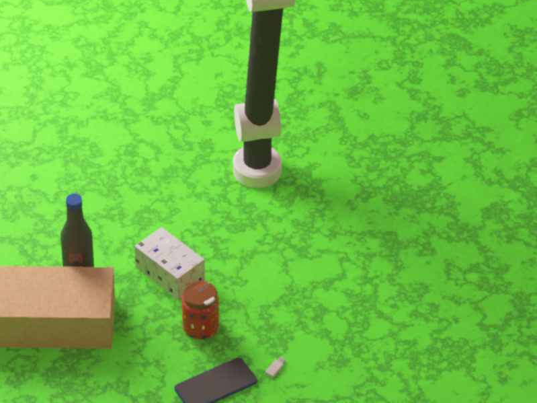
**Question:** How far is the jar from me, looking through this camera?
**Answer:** 4.42 metres

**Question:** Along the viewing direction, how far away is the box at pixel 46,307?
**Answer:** 4.42 metres

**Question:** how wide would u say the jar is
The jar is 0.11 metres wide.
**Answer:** 0.11 metres

